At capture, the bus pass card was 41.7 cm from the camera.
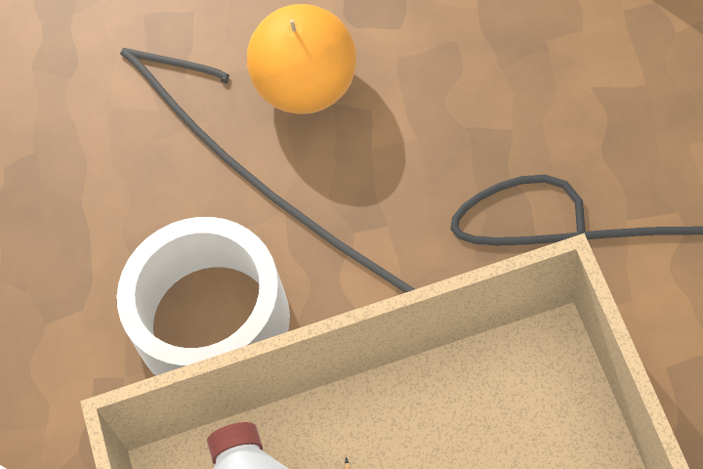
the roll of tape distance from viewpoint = 93.4 cm
